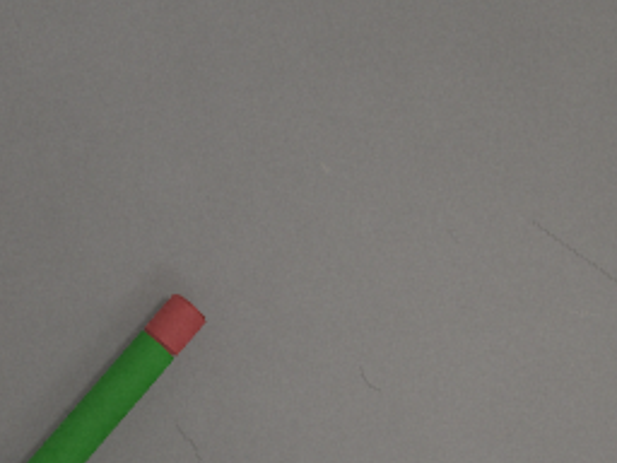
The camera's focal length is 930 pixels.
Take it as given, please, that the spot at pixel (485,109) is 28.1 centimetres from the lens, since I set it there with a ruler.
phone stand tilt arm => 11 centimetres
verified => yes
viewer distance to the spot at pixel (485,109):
28.1 centimetres
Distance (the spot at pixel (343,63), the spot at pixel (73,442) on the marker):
13.2 centimetres
